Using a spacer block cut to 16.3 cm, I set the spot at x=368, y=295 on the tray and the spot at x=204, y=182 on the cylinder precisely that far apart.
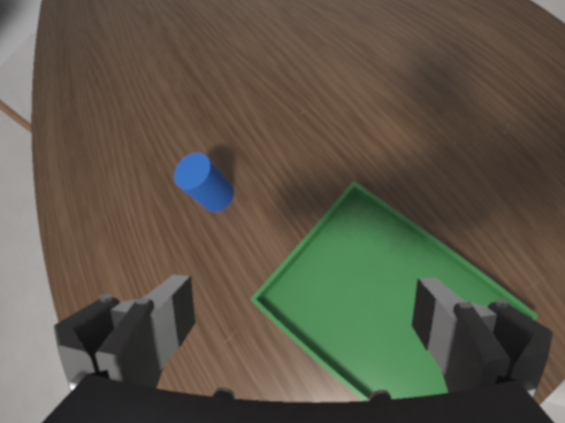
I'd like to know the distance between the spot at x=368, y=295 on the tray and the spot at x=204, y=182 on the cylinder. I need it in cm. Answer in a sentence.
From the spot at x=368, y=295 on the tray to the spot at x=204, y=182 on the cylinder it is 16.3 cm.
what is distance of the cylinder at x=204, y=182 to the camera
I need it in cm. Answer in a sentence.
The cylinder at x=204, y=182 is at a depth of 28.2 cm.
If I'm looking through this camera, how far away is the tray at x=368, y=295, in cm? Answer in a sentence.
The camera is separated from the tray at x=368, y=295 by 26.2 cm.
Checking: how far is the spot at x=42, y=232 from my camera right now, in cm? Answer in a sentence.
Seen from the camera, the spot at x=42, y=232 lies at a depth of 39.6 cm.
